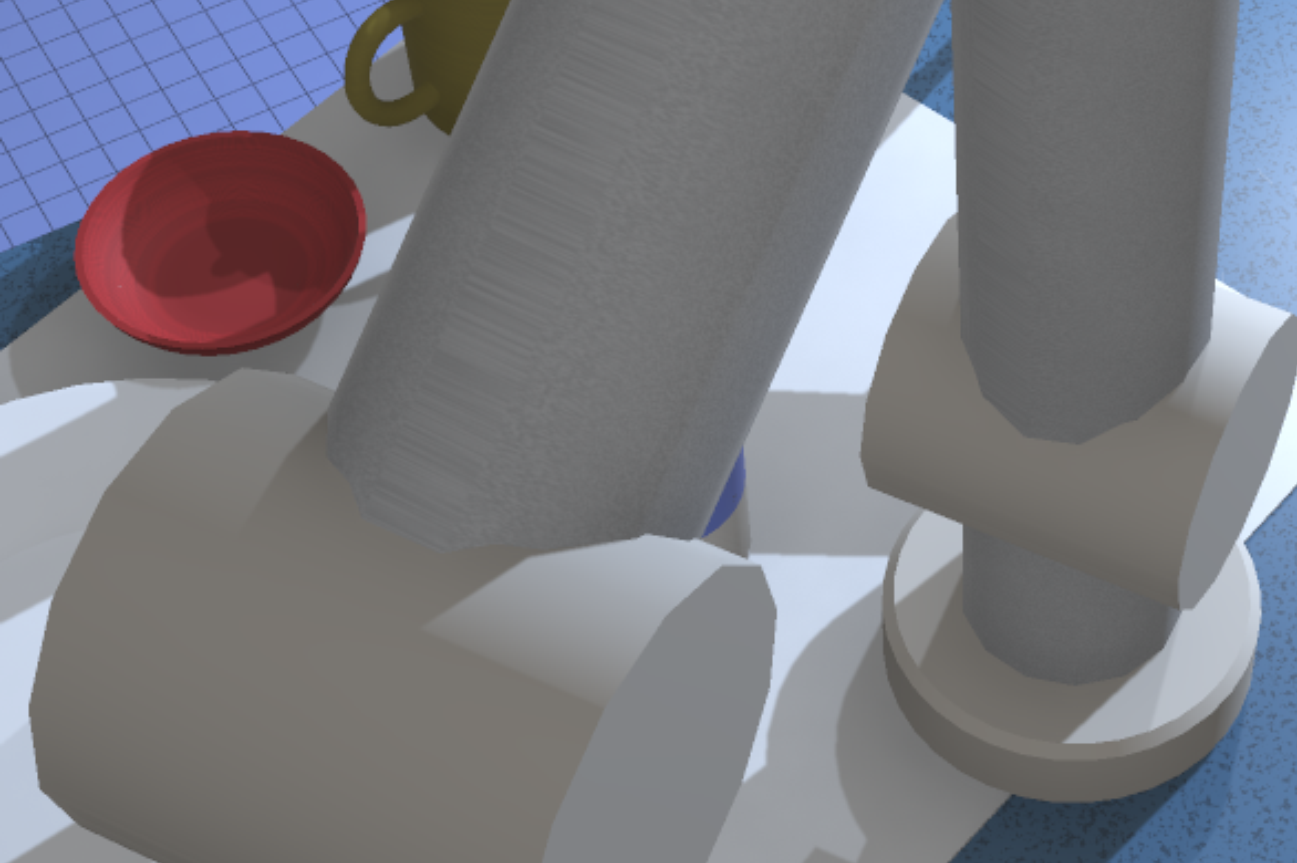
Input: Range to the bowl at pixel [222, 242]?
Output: 114.6 cm
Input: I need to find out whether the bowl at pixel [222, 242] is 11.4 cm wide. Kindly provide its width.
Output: 10.7 cm
